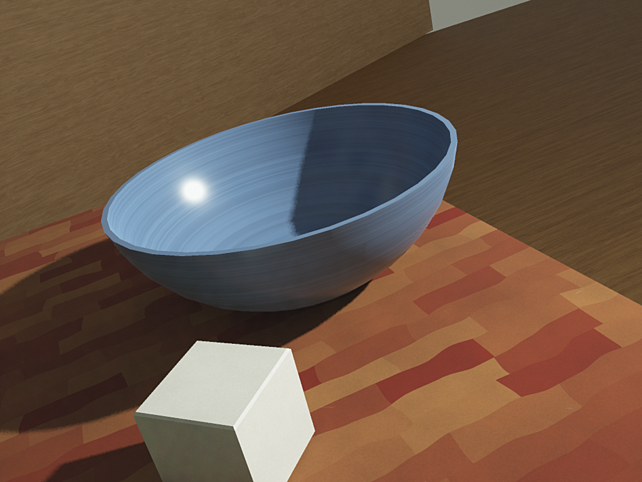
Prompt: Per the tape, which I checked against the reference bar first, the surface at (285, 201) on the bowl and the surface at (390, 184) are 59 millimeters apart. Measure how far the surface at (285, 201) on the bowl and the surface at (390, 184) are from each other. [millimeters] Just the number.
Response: 59

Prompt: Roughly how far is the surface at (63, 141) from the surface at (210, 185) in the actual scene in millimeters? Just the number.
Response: 2515

